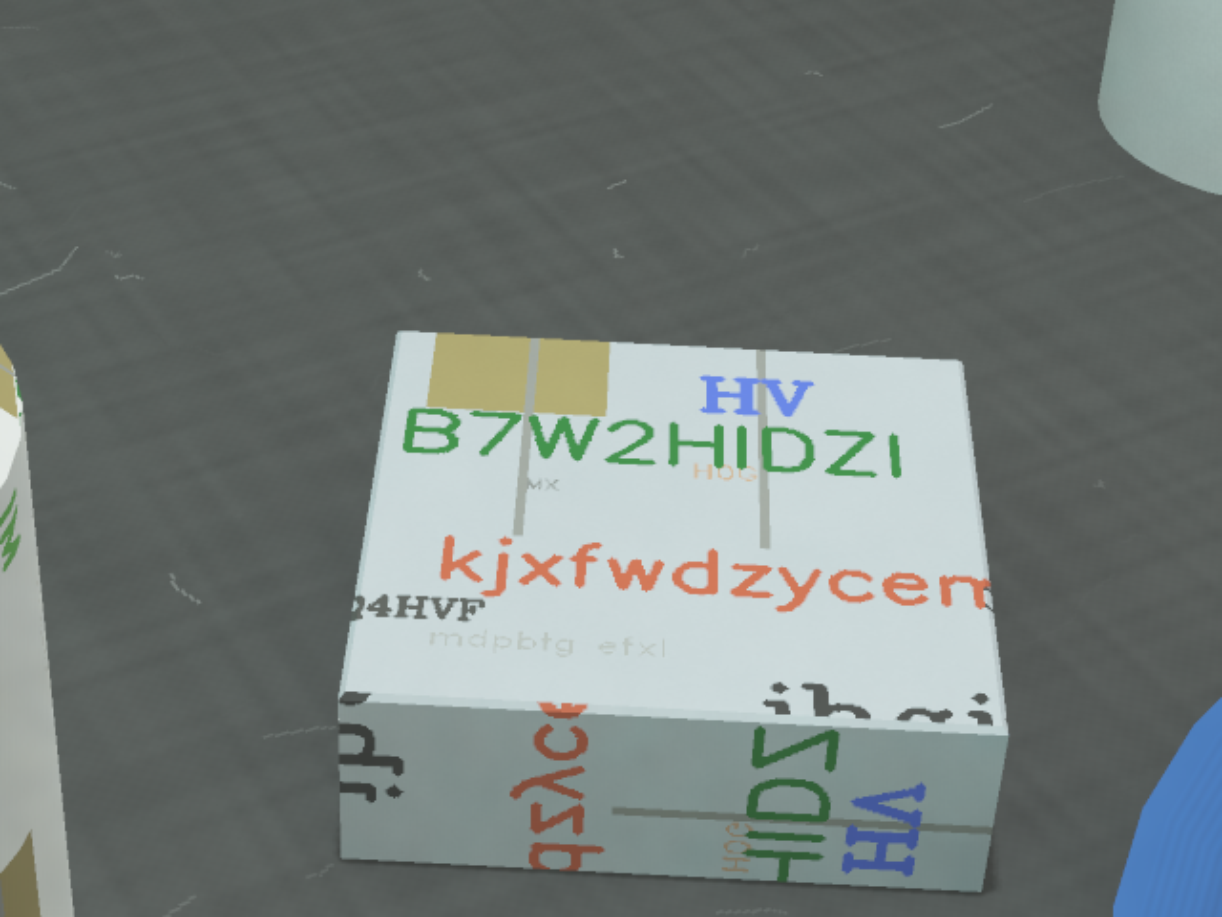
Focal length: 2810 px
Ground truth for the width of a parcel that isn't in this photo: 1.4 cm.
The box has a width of 8.1 cm.
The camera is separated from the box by 35.5 cm.
